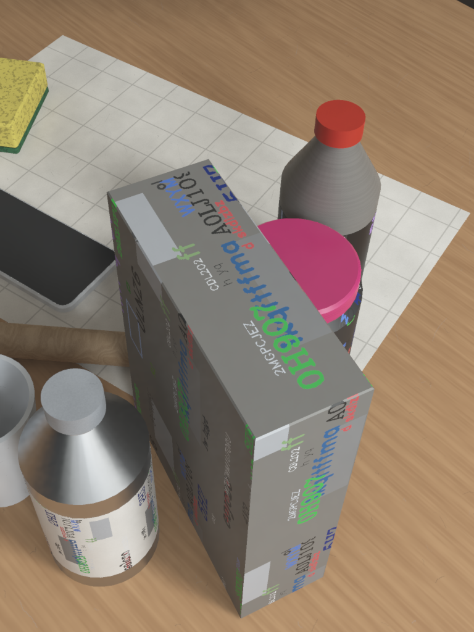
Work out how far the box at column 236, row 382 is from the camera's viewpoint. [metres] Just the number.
0.36

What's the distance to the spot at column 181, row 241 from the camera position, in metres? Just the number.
0.41

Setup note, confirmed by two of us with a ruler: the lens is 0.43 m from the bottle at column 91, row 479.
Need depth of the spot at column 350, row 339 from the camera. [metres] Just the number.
0.55

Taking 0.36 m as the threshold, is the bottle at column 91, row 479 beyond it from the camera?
yes

